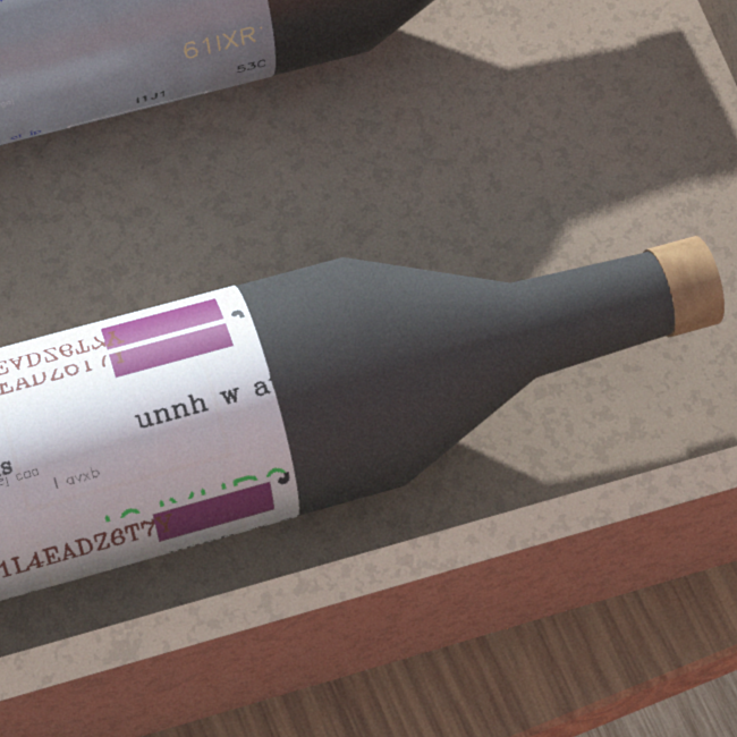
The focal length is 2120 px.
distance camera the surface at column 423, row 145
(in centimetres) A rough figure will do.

Approximately 76 cm.

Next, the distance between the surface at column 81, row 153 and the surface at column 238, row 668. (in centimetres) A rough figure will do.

Approximately 21 cm.

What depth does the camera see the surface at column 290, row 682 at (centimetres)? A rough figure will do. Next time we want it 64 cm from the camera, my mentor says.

Approximately 67 cm.

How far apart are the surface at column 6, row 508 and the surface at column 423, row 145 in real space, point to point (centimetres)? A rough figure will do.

Approximately 22 cm.

